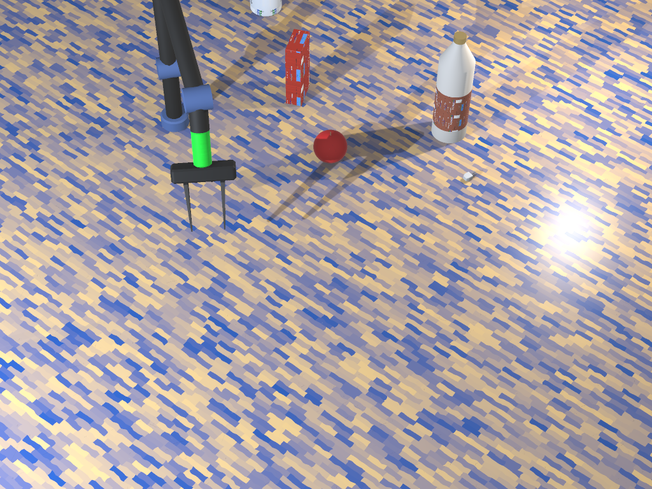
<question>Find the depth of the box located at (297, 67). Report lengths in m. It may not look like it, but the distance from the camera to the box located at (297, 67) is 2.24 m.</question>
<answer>2.24 m</answer>
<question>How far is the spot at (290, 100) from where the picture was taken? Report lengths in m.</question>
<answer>about 2.31 m</answer>
